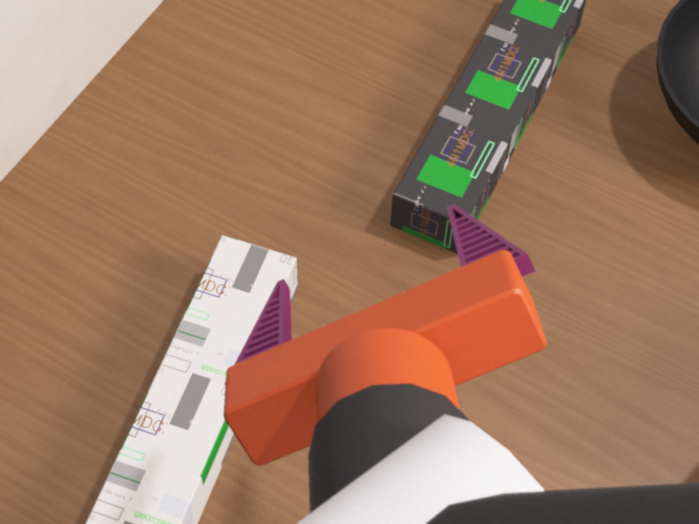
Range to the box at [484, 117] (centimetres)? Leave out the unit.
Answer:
80.2
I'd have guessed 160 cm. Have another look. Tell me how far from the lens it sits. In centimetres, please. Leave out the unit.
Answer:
80.2
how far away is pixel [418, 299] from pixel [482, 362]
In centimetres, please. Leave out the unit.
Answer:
3.4
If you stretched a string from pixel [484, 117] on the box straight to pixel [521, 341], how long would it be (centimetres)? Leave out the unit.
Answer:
34.5
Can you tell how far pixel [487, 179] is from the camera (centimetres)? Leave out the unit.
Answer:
77.9
